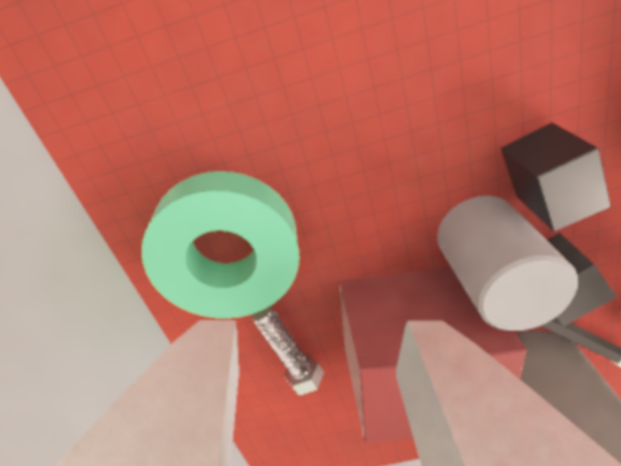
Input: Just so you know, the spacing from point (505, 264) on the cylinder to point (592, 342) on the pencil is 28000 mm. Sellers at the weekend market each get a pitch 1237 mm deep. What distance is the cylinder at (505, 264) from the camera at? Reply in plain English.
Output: Maybe 168 mm.
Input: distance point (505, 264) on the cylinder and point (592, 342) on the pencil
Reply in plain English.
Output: I think there's been a mix-up: it looks like 130 mm, not 28000 mm.
